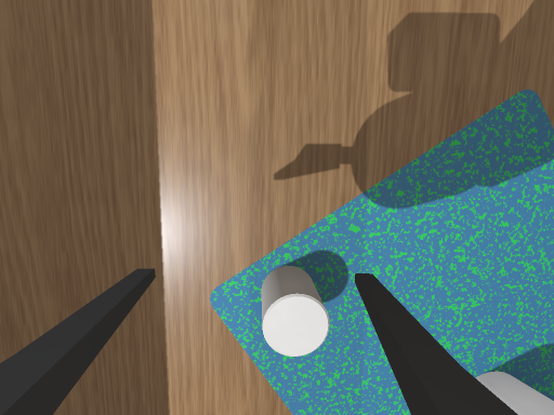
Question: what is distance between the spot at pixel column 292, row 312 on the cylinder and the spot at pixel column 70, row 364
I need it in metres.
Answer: 0.14

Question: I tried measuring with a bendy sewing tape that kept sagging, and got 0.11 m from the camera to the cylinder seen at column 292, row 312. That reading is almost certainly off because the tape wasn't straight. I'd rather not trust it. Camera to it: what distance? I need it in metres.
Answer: 0.18

